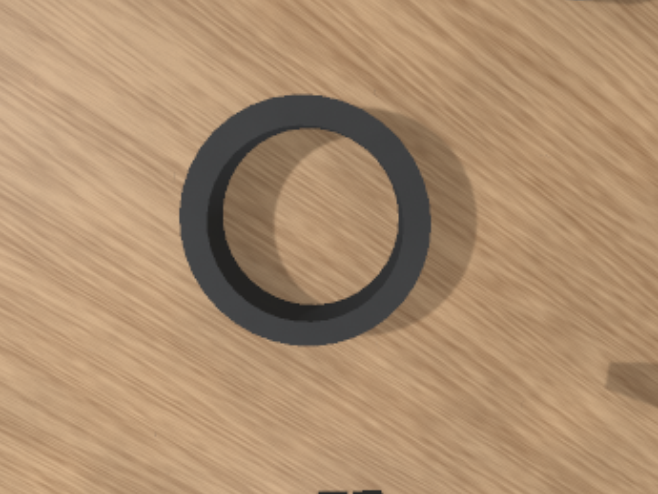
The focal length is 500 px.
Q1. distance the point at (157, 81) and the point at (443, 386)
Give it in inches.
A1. 7.1

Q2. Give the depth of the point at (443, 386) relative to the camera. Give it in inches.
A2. 9

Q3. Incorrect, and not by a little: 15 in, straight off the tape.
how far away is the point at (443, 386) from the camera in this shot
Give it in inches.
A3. 15

